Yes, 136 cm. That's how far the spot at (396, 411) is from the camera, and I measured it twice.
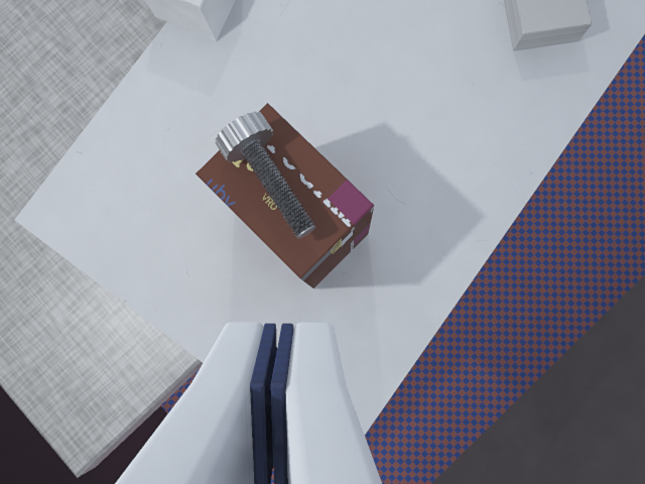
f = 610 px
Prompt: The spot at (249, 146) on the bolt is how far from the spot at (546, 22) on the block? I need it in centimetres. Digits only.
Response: 26

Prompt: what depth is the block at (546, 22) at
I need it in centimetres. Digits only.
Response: 46

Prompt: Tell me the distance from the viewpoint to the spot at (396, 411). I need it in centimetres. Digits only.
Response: 136

